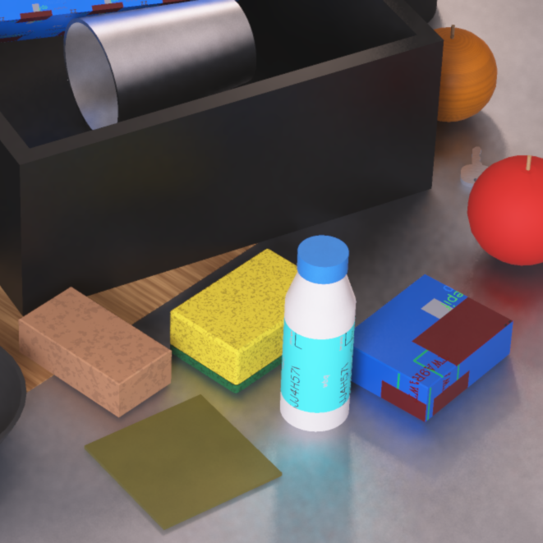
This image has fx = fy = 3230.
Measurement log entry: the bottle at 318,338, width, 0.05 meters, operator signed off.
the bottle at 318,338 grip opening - 0.05 meters.
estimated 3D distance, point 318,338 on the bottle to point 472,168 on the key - 0.35 meters.
